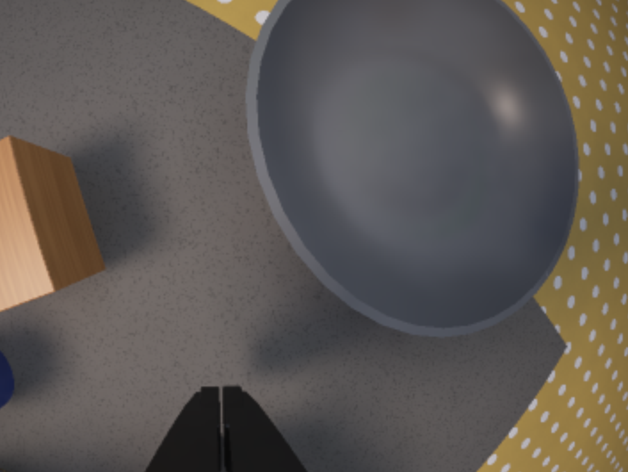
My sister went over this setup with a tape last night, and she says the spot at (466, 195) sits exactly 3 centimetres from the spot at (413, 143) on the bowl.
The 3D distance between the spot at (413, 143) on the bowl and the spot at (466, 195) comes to 3 centimetres.
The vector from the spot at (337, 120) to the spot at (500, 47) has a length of 8 centimetres.
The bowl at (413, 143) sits 14 centimetres from the camera.
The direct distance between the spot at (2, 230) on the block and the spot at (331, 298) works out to 11 centimetres.
